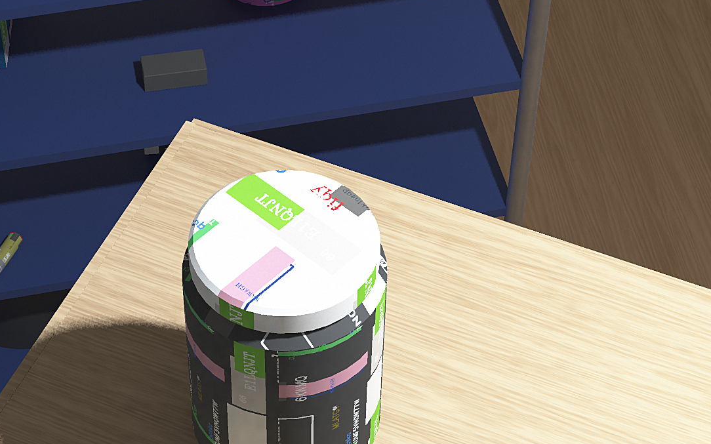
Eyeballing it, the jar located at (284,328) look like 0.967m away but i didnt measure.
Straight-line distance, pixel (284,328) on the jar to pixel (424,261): 0.189m.
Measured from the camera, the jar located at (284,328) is 0.785m away.
